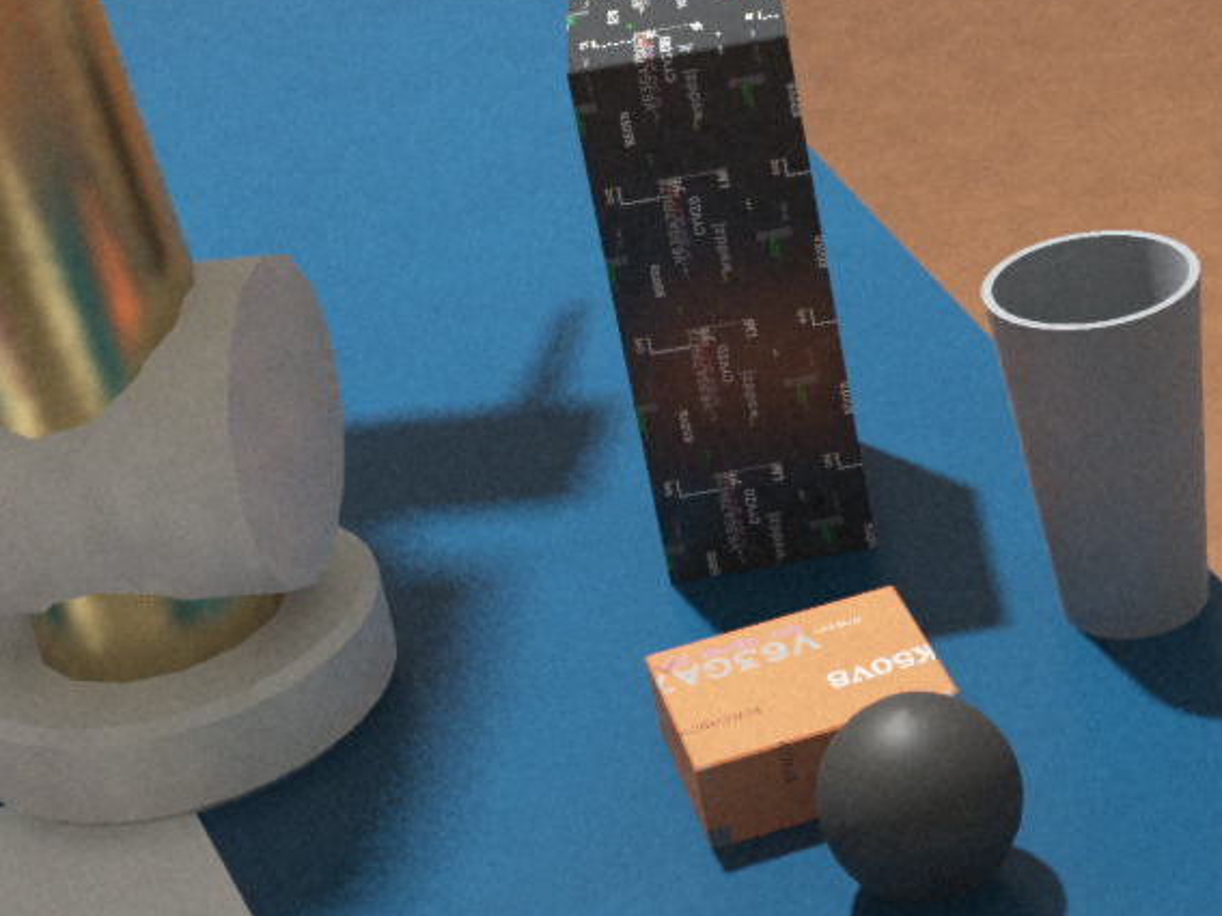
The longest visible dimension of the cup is 12.4 cm.
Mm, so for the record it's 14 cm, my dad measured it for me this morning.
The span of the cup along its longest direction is 14 cm.
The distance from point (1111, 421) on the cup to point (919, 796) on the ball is 16.5 cm.
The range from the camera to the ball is 92.8 cm.
